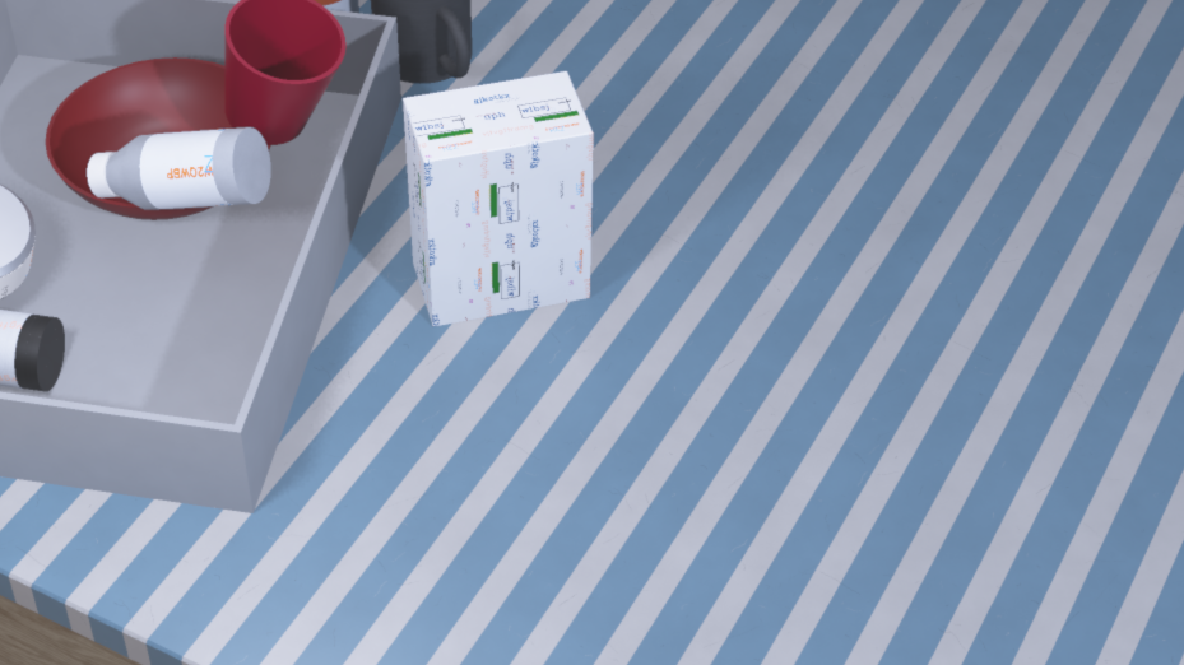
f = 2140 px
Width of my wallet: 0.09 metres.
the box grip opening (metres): 0.12
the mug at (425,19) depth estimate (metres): 1.55
